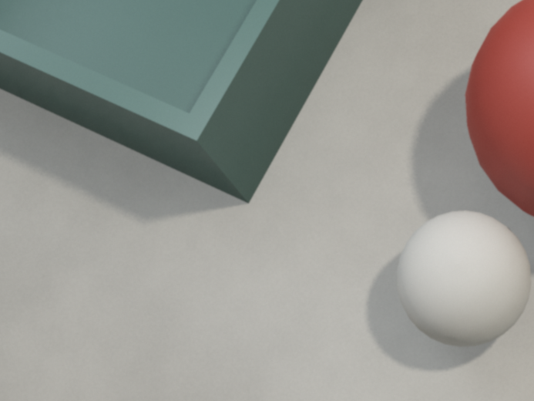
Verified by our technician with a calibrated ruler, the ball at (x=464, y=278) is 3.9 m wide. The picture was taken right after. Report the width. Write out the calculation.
3.9 m can't be right, so I'll go by the picture.
Distance ≈ 32.1 cm
Endpoints: (396, 282), (530, 275)
Size in pixels = √((530 - 396)² + (282 - 275)²) = 134 px
Focal length ≈ 1120 px
Physical size = distance · size in pixels / focal length = 32.1 · 134 / 1120 = 3.8 cm
